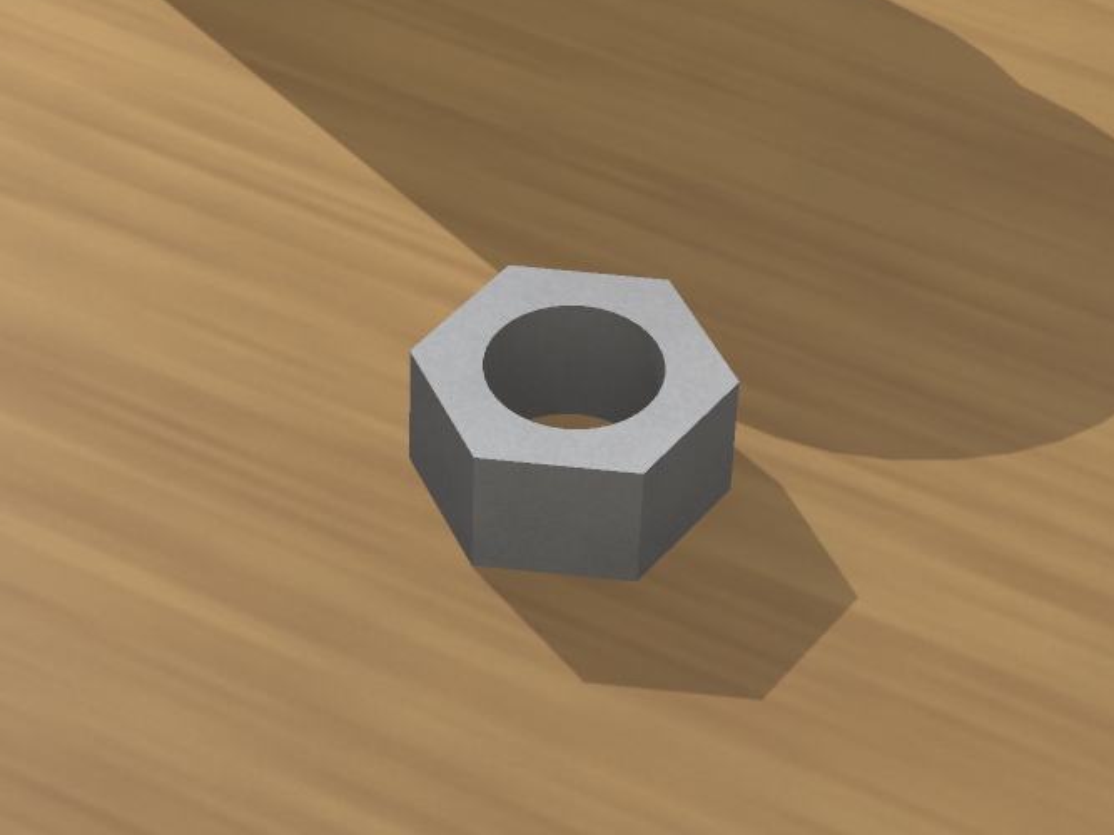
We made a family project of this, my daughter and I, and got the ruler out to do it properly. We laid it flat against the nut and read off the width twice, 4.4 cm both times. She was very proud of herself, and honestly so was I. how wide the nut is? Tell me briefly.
4.4 cm
